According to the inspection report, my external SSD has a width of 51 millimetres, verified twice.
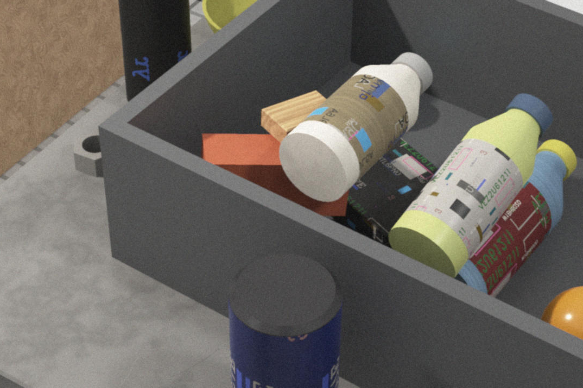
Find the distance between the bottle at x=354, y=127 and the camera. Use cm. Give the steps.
Real size: about 5.2 cm
Edge pixels: (332, 94), (387, 151)
Size in pixels = sqrt((387 - 332)^2 + (151 - 94)^2) = 79 px
Focal length: about 1470 px
Depth = focal length * real size / size in pixels = 1470 * 5.2 / 79 = 96.8 cm
